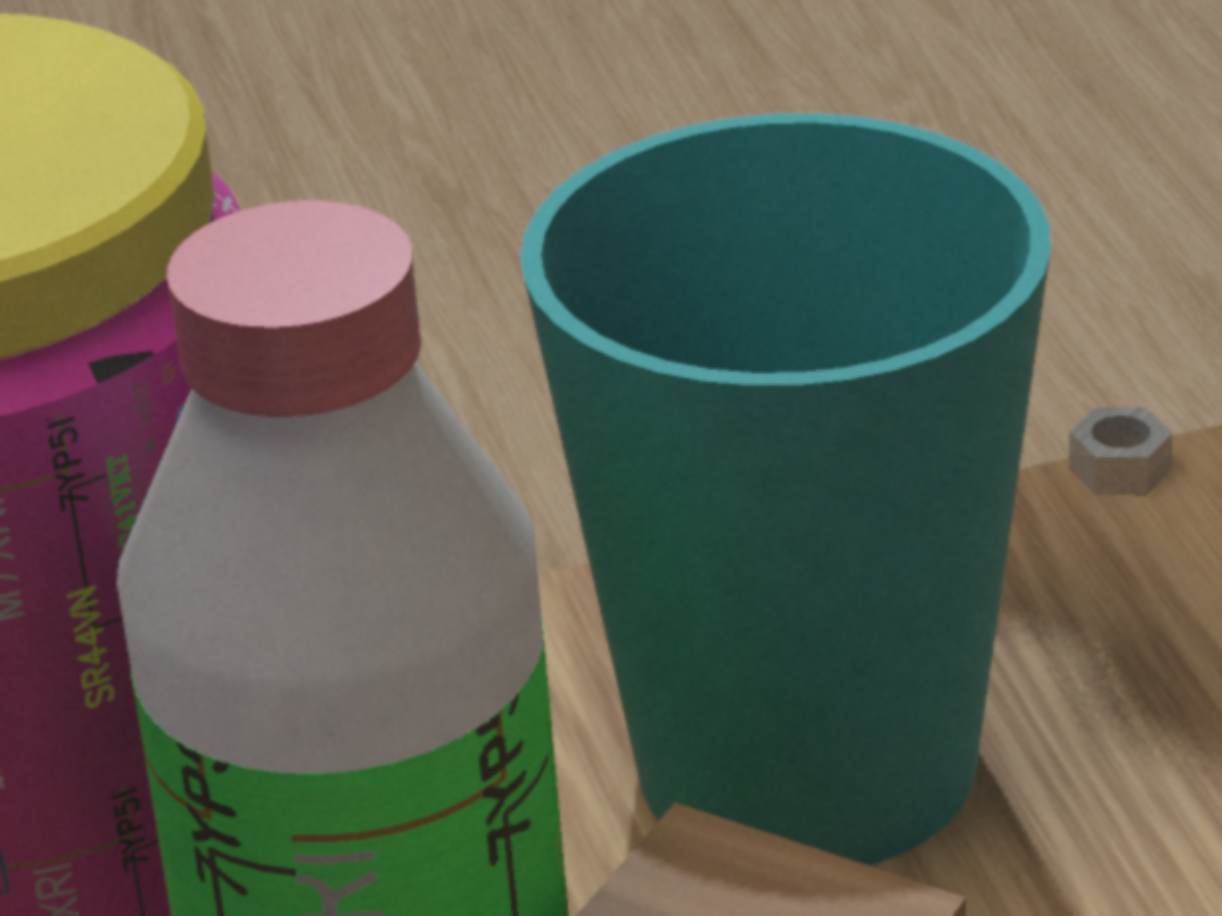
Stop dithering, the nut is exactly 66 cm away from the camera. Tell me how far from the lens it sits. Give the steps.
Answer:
Distance from the camera = 66.0 cm, as given
So the depth is 66.0 cm.
